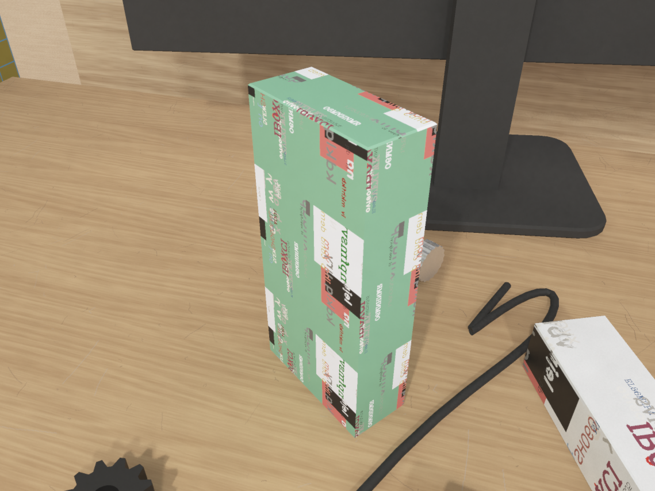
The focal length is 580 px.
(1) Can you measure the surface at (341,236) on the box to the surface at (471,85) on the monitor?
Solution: 10.2 in.
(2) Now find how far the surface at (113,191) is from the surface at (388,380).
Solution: 13.1 in.
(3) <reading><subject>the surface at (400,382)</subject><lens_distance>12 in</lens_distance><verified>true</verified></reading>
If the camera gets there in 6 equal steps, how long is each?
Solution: 2 in.
